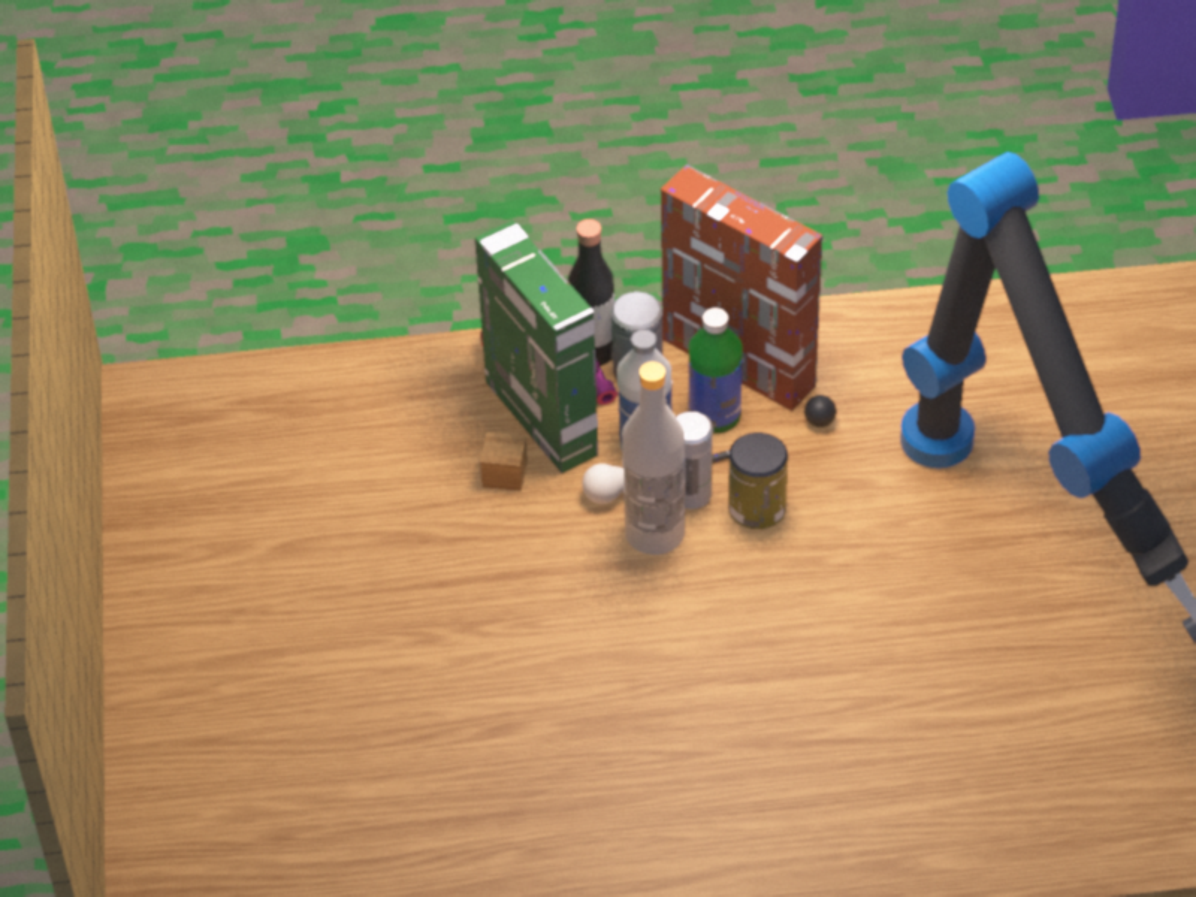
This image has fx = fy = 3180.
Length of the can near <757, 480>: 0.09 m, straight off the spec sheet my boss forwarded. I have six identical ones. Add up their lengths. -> That comes to 0.54 m.
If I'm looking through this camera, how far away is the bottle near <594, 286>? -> It's 2.97 m away.
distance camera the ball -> The depth is 2.97 m.
